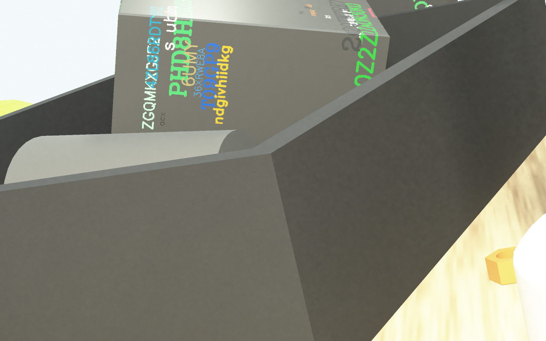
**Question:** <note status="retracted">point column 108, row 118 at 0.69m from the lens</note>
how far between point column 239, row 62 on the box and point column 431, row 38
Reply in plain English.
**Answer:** Looks like 0.2m.

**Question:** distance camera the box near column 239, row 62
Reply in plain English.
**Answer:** Somewhere near 0.53m.

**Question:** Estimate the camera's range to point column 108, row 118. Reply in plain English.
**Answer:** Somewhere near 0.71m.

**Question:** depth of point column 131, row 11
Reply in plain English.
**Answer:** It's about 0.52m away.

